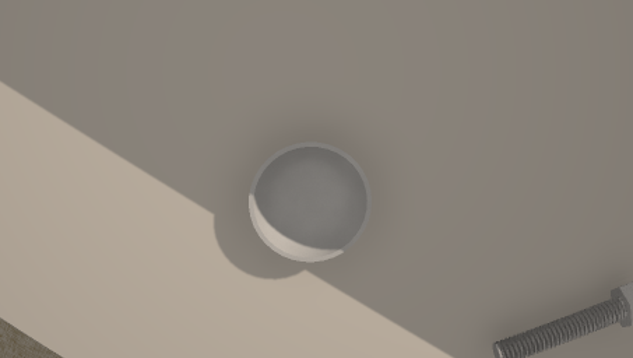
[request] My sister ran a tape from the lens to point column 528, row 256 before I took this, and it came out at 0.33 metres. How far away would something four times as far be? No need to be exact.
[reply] 1.32 metres
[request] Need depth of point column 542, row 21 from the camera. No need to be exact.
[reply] about 0.3 metres
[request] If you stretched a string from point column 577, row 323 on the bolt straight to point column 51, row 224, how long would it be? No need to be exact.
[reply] about 0.32 metres
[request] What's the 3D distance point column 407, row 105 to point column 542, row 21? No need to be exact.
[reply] about 0.09 metres
